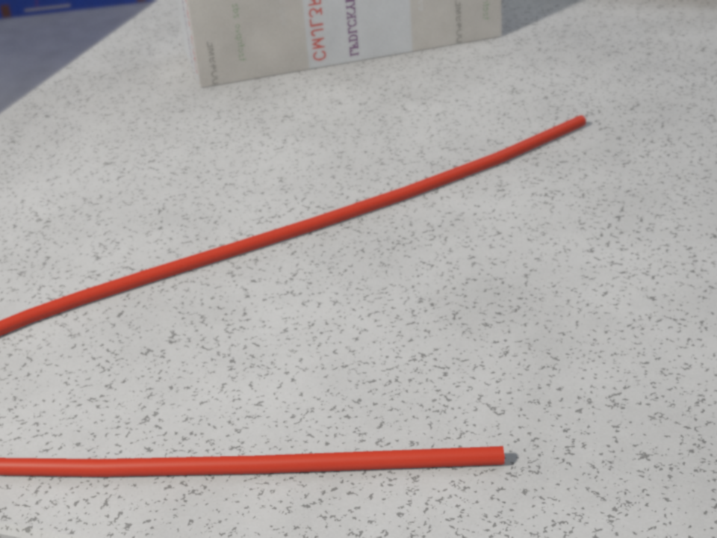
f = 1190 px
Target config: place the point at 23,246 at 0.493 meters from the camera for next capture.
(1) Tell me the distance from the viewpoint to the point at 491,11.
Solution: 0.604 meters.
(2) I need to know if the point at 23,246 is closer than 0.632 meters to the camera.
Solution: Yes.
